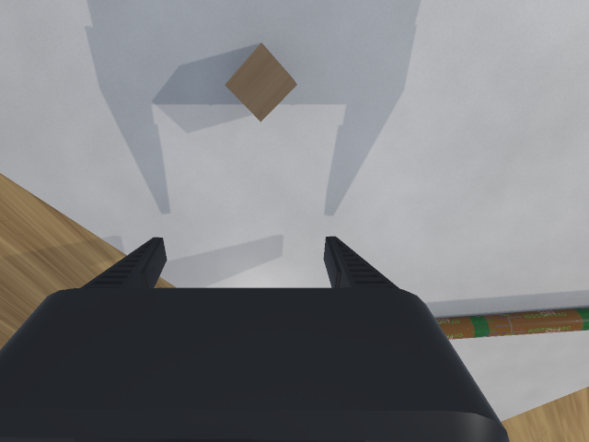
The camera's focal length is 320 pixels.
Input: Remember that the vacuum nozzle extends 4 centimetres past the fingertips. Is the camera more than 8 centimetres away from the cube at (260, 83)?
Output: Yes.
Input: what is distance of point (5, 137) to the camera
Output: 13.2 centimetres.
